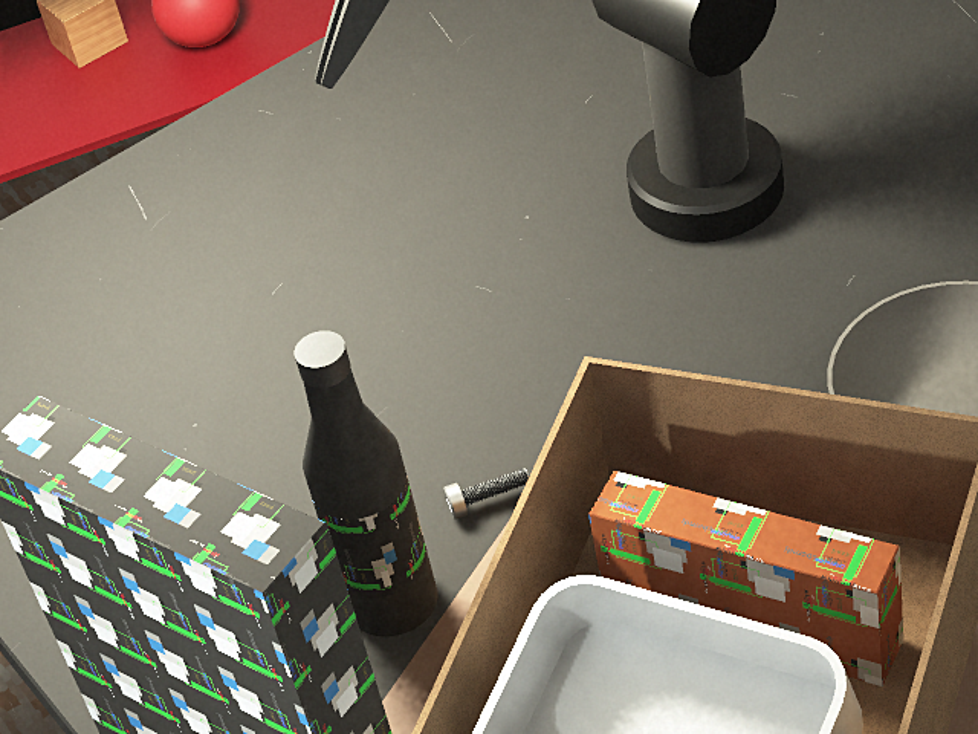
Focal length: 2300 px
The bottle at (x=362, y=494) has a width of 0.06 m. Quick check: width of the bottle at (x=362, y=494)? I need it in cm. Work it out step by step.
Physical span ≈ 6.0 cm, as given
There's nothing to calculate: the width is 6.0 cm.
